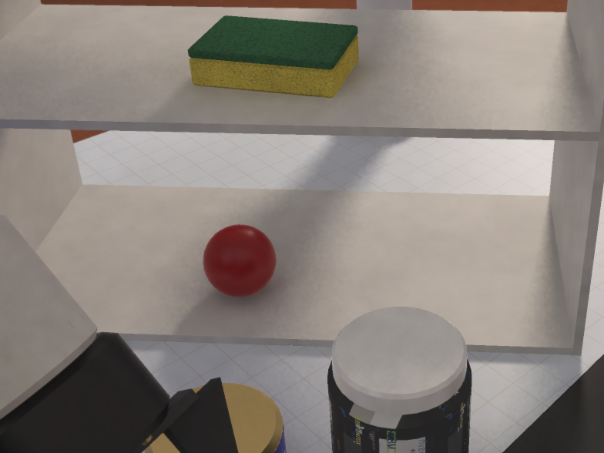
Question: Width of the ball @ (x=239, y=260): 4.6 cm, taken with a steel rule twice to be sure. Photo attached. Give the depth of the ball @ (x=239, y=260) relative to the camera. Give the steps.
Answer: Actual size: about 4.6 cm (your figure)
Edges: (203, 260), (275, 260)
Size in the image = 275 - 203 = 72 px
Focal length: about 890 px
Distance = focal length * actual size / size in the image = 890 * 4.6 / 72 = 56.9 cm
